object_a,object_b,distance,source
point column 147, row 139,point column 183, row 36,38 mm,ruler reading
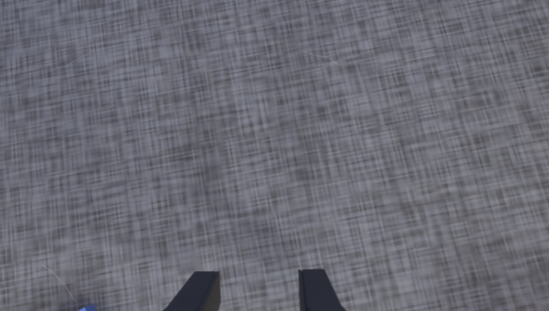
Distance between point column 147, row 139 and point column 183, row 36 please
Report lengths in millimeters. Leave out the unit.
38
